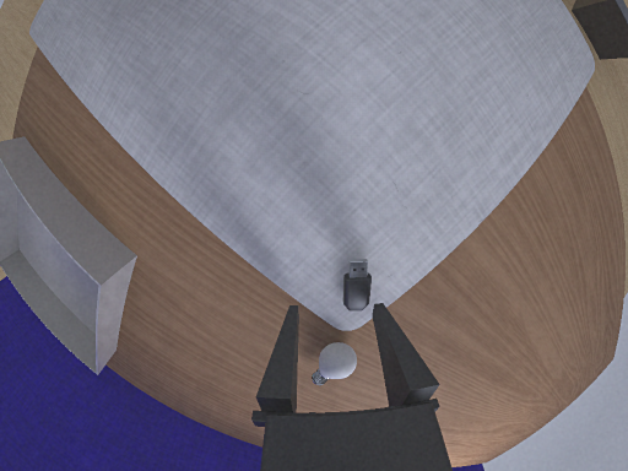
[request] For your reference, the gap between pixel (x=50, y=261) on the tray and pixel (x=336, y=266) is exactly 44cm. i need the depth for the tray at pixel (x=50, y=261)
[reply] Depth: 23.3cm.
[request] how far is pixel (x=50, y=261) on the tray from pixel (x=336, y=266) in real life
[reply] I get 44cm.
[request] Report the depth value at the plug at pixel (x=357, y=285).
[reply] The depth is 21.2cm.
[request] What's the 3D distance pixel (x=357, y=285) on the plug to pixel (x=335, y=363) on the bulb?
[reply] Straight line: 8.7cm.
